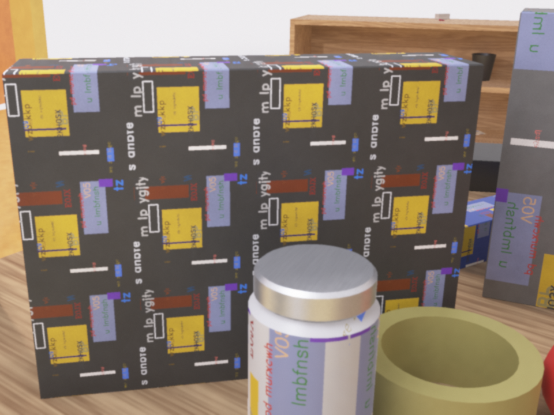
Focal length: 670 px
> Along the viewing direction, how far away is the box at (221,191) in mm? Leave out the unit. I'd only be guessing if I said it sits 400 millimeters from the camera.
389
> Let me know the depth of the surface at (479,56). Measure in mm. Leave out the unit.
2162
